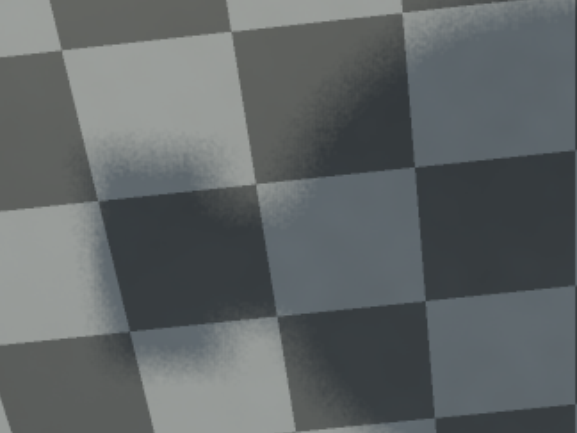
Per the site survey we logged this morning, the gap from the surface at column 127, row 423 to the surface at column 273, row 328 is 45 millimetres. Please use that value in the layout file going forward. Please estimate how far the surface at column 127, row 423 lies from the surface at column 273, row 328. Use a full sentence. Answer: Going straight from the surface at column 127, row 423 to the surface at column 273, row 328 covers 45 millimetres.
